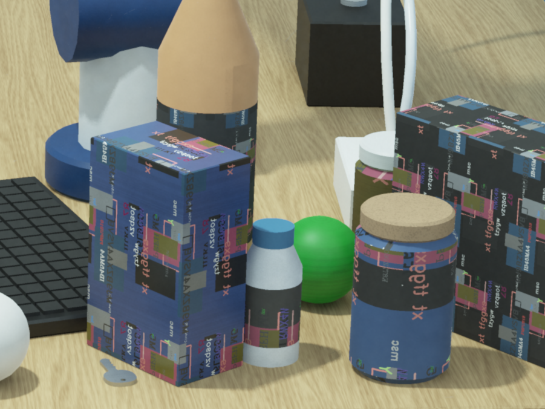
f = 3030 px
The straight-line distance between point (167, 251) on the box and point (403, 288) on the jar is 17 cm.
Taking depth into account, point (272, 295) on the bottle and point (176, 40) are 22 cm apart.
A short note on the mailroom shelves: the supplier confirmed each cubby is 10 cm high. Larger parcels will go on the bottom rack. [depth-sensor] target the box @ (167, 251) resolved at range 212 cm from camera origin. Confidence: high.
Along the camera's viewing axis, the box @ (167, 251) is 212 cm out.
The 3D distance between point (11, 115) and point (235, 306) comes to 60 cm.
